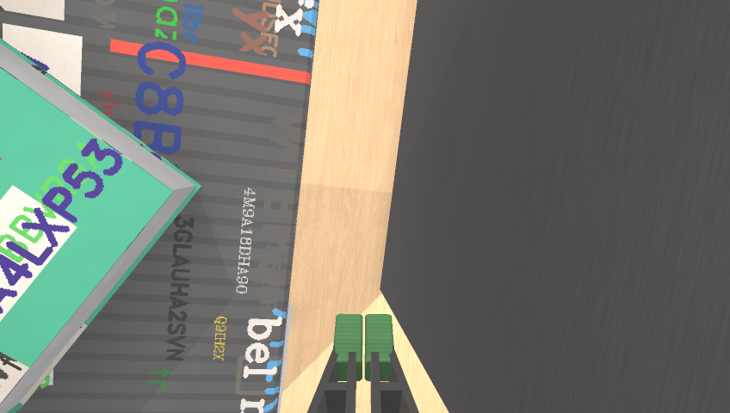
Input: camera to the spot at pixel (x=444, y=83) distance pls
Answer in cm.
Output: 68.7 cm
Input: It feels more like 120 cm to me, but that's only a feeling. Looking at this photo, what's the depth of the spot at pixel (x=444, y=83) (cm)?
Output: 68.7 cm
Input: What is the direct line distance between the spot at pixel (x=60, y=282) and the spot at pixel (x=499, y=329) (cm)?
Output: 42.3 cm
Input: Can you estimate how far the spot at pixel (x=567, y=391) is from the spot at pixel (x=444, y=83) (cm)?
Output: 56.3 cm
